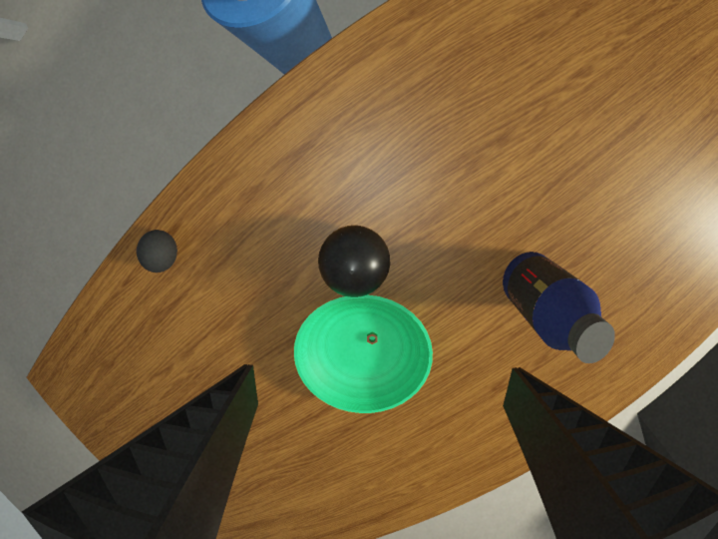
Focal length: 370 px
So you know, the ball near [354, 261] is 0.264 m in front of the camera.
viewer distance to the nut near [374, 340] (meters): 0.336
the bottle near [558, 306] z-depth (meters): 0.224
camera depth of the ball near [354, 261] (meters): 0.264
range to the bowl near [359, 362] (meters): 0.348
